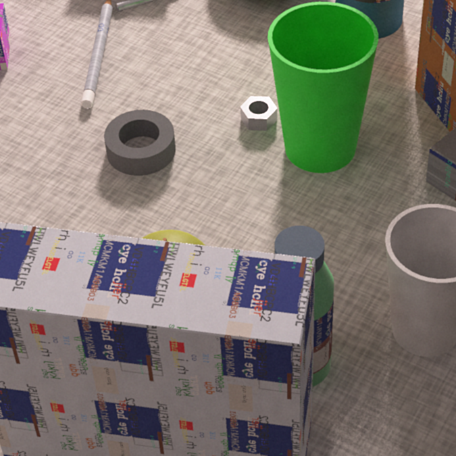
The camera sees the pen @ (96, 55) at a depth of 101.1 cm.
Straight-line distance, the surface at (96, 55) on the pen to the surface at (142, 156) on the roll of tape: 14 cm.
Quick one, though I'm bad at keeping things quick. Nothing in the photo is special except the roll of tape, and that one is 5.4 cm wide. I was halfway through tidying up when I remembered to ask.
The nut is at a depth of 95.2 cm.
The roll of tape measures 5.4 cm across.
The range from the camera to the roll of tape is 91.7 cm.
